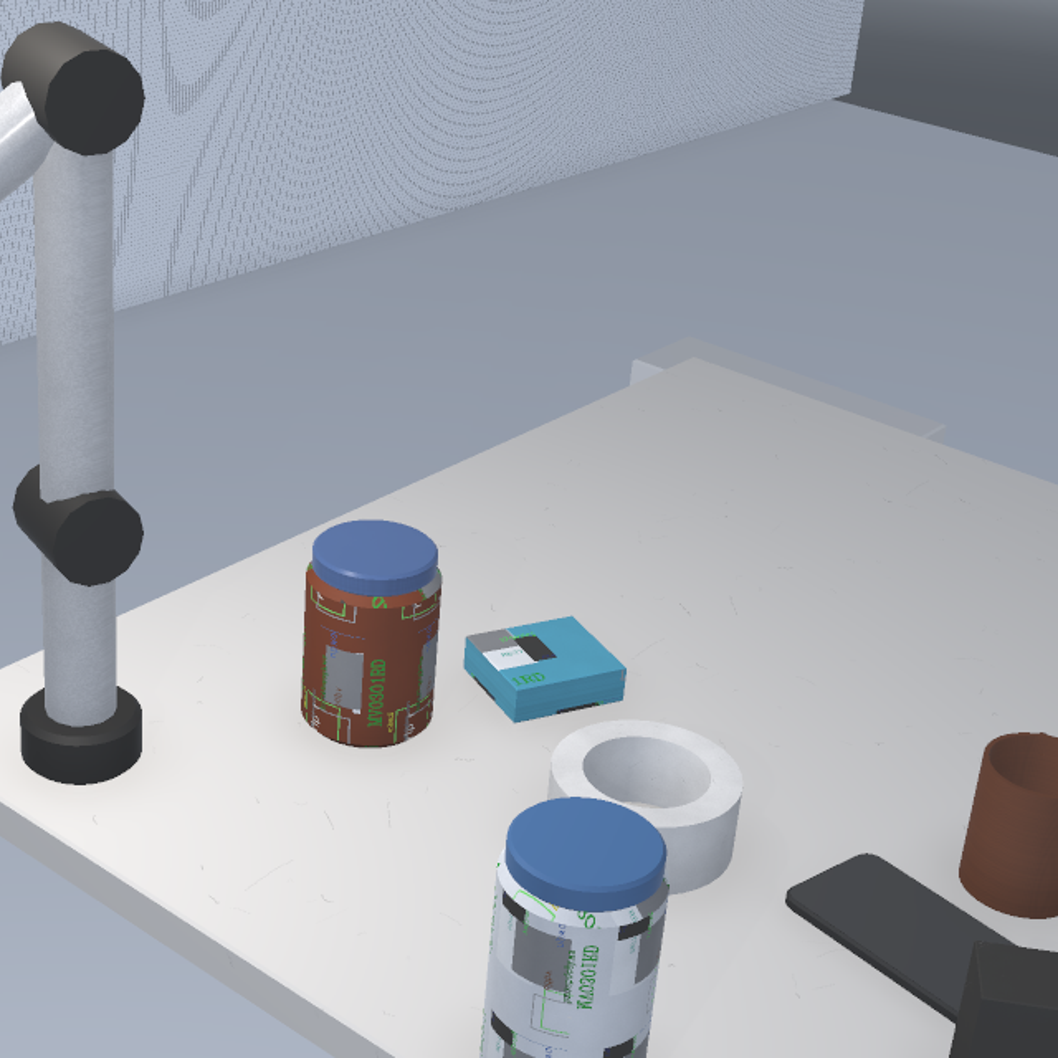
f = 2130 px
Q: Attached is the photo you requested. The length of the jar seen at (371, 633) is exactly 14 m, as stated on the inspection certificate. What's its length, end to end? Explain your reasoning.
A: 14 m can't be right, so I'll go by the picture.
Depth ≈ 134.6 cm
Opposite edges: (365, 748), (376, 521)
Apparent size = sqrt((376 - 365)^2 + (748 - 521)^2) = 227 px
Actual size = depth * apparent size / focal length = 134.6 * 227 / 2130 = 14.3 cm
